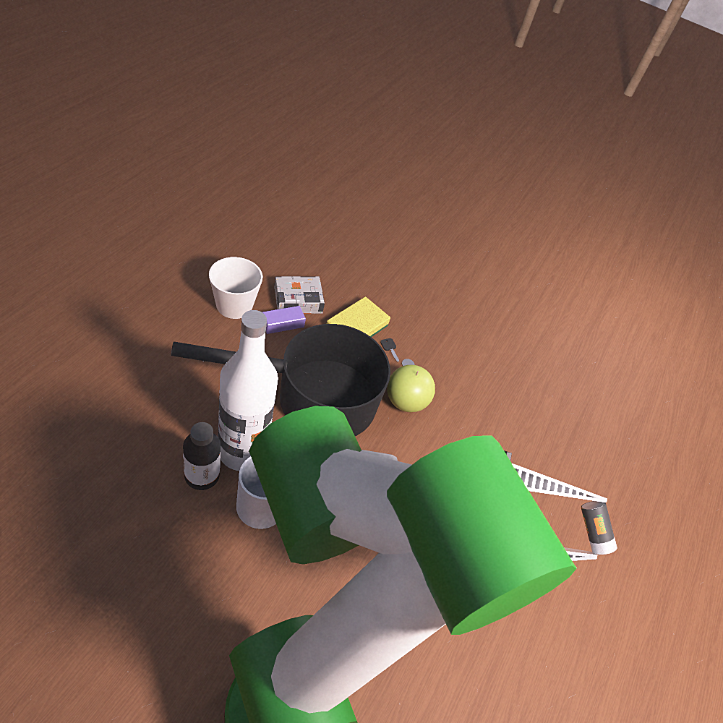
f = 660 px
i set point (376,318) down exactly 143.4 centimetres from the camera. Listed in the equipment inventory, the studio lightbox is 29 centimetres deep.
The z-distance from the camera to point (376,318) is 143.4 centimetres.
